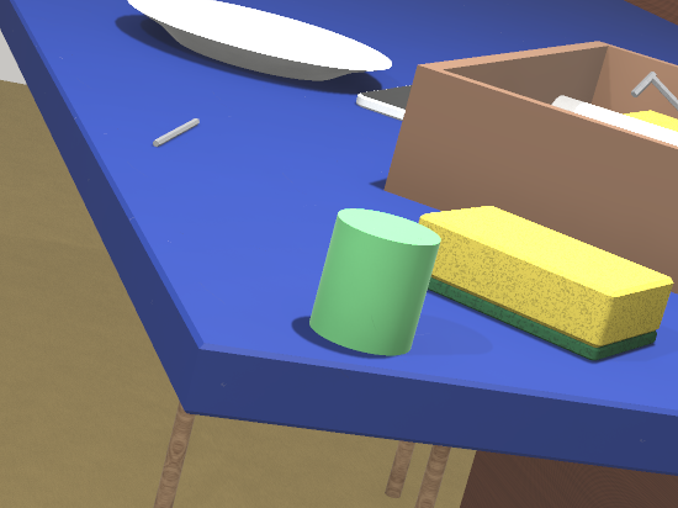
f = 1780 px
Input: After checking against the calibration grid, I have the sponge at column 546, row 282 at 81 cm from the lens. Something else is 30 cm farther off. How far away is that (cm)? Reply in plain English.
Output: It works out to 111 cm.
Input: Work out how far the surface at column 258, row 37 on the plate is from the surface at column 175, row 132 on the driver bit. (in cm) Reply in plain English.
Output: 40.2 cm
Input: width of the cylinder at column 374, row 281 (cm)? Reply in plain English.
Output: 4.3 cm
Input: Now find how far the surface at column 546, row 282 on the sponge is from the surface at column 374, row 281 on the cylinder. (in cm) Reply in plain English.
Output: It comes to 11.8 cm.
